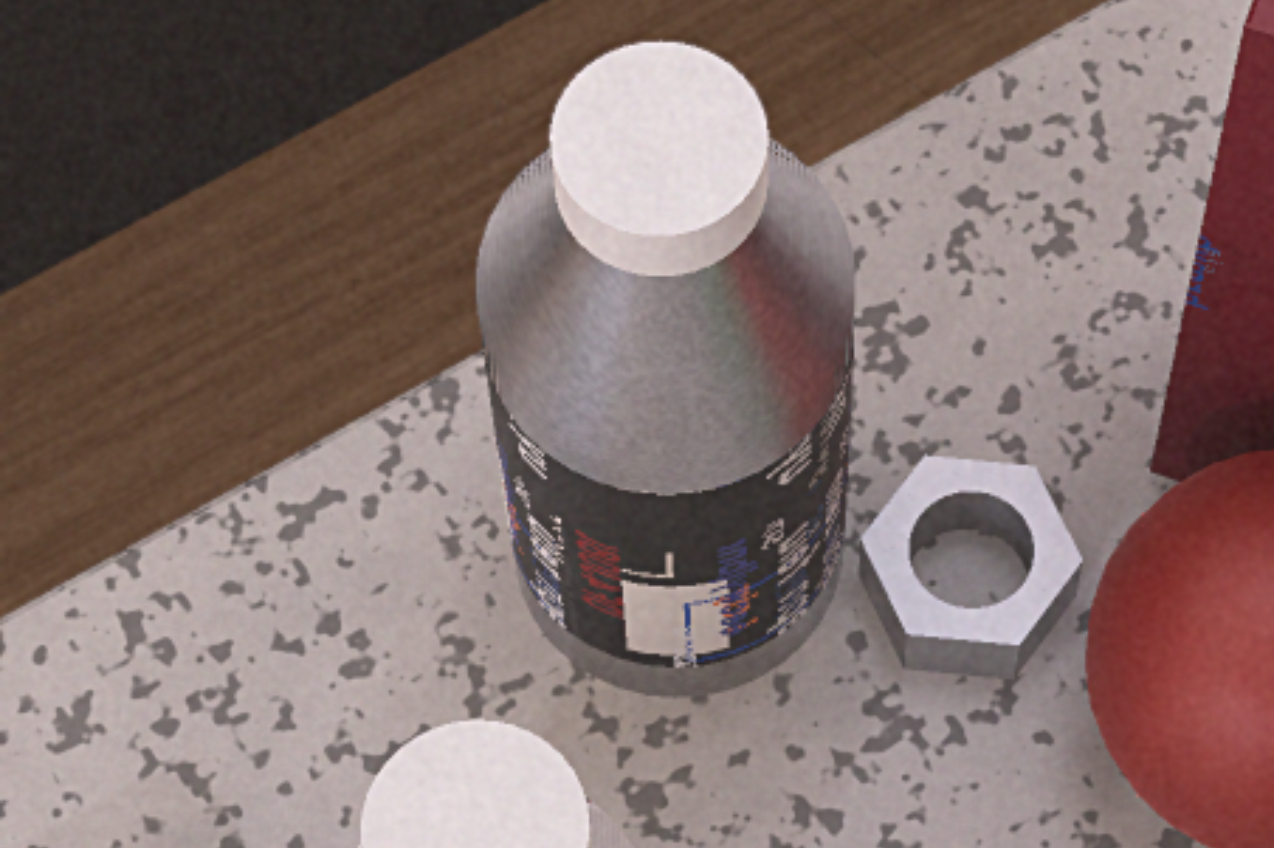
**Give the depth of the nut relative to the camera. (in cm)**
73.2 centimetres, roughly.

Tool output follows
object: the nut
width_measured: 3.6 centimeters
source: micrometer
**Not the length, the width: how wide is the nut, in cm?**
3.6 centimetres wide.

